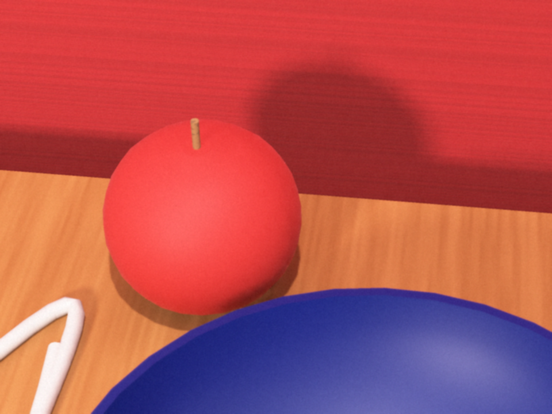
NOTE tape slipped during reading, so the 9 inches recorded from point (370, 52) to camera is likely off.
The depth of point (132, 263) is 16 inches.
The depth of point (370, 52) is 20 inches.
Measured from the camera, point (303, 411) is 15 inches away.
